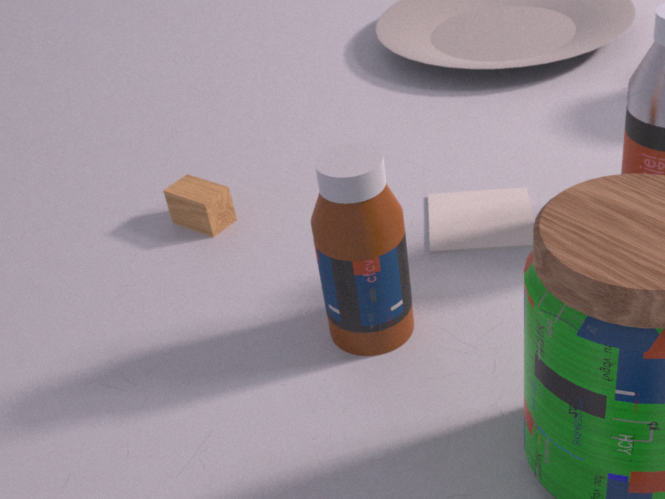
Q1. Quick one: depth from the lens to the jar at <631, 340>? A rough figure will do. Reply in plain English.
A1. The camera is 10 inches from the jar at <631, 340>.

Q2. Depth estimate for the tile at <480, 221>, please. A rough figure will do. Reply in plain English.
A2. Roughly 19 inches.

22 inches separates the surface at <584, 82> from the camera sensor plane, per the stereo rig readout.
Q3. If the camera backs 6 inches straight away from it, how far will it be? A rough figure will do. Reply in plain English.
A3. That would be 28 inches.

